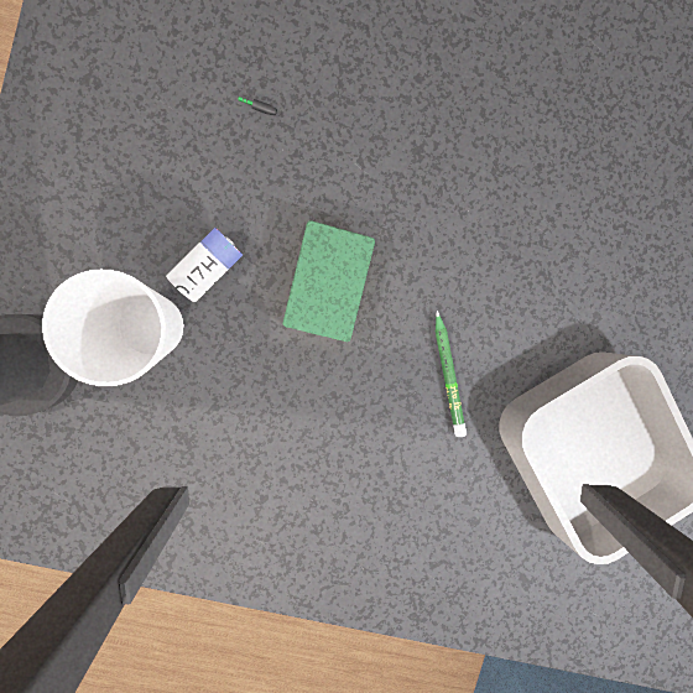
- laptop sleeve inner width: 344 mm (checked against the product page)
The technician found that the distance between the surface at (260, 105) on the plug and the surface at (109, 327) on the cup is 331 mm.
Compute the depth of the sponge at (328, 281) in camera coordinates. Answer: around 518 mm
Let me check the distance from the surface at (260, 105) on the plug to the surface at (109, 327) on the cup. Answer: 331 mm
